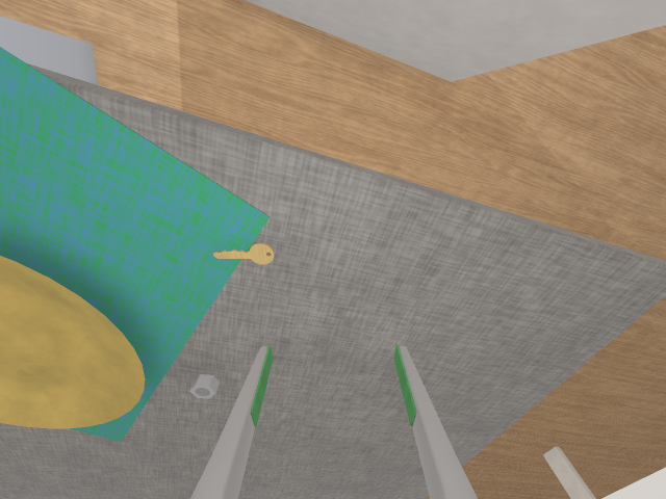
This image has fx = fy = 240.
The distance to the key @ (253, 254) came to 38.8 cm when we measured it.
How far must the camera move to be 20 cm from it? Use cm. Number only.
18.8

